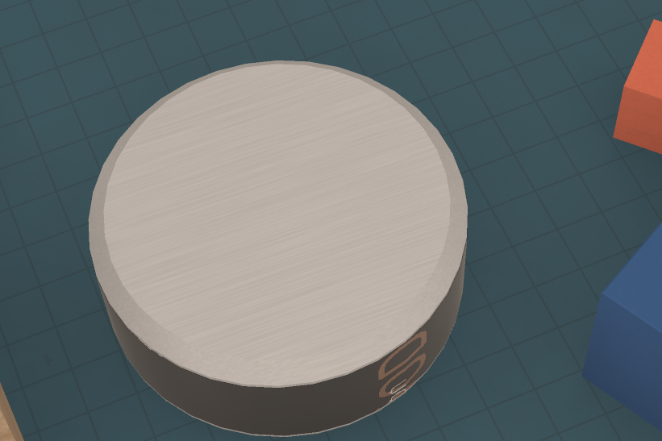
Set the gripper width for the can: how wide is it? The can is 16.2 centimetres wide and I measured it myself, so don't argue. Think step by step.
True size ≈ 16.2 cm, as given
No estimate is needed, so the answer is 16.2 cm.
